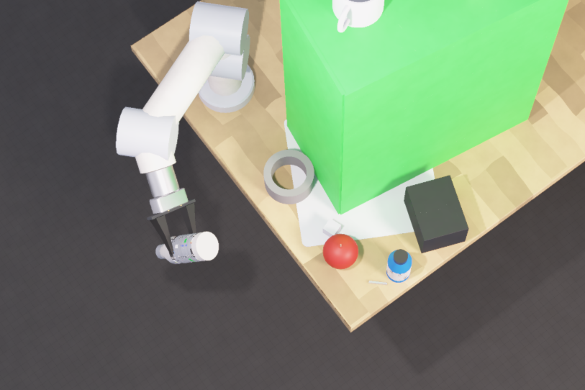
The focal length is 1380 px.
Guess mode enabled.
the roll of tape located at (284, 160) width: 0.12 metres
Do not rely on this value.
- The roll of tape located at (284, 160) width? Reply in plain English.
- The width of the roll of tape located at (284, 160) is 0.11 metres.
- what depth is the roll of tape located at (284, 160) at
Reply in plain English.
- Seen from the camera, the roll of tape located at (284, 160) lies at a depth of 2.97 metres.
